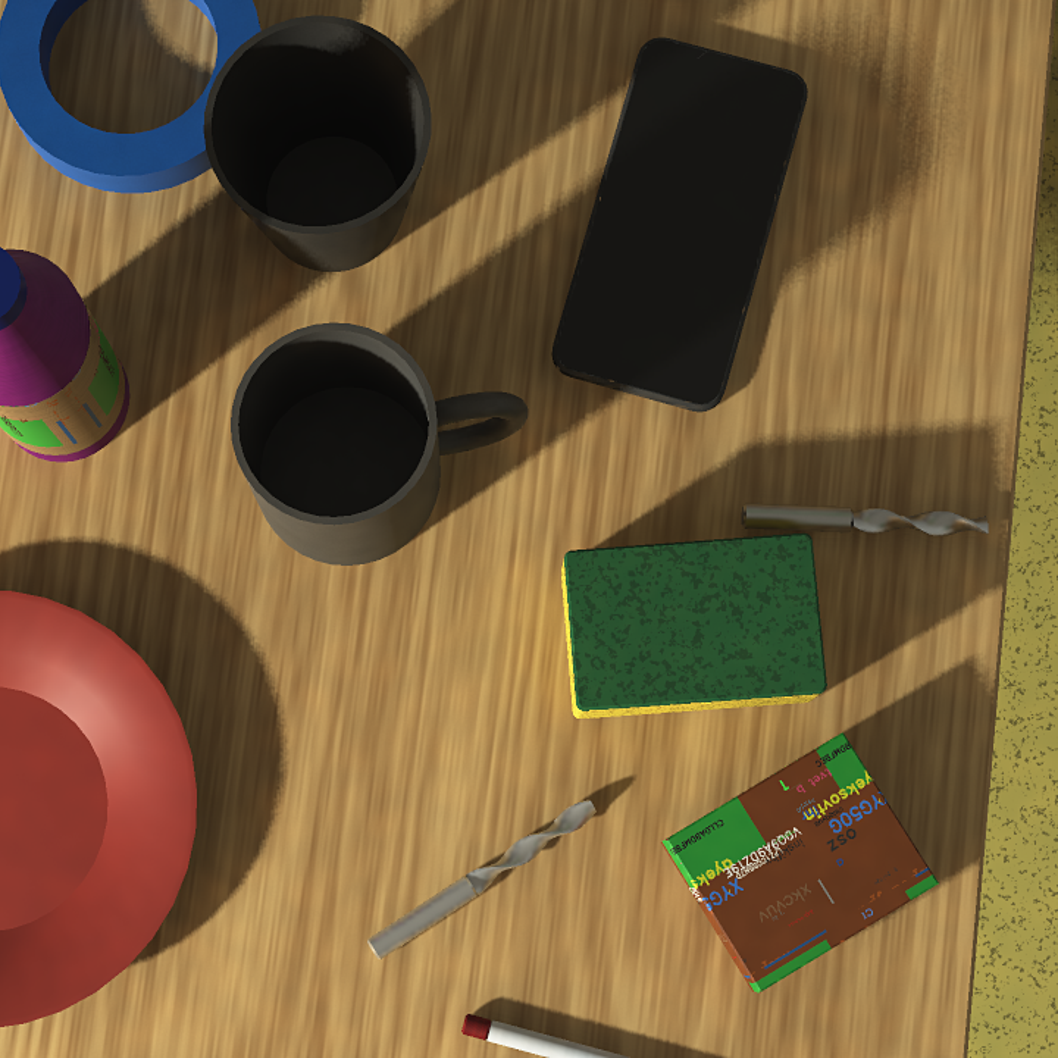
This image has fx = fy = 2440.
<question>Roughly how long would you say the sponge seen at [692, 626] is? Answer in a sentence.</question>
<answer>My estimate is 0.1 metres.</answer>
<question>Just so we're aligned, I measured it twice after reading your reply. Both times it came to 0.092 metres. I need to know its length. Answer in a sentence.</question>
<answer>It's 0.092 metres long.</answer>
